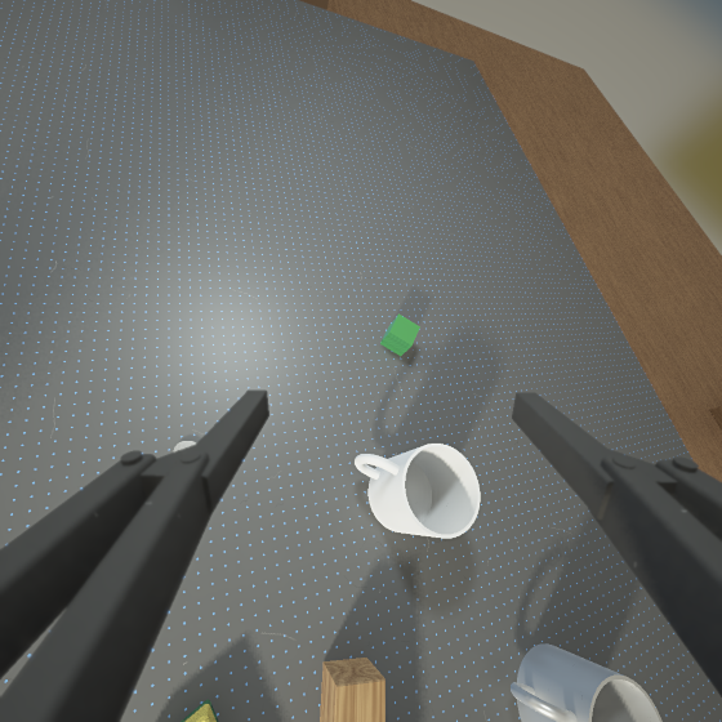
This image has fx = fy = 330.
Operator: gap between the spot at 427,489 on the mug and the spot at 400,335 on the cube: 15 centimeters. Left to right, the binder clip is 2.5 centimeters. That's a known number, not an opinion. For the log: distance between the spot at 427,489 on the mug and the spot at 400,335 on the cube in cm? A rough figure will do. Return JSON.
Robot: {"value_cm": 15}
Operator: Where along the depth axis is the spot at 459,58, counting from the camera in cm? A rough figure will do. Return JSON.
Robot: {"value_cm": 74}
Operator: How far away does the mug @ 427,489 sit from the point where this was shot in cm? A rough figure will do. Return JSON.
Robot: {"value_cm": 30}
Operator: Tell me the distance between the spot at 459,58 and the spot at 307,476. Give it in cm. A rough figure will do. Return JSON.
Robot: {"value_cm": 95}
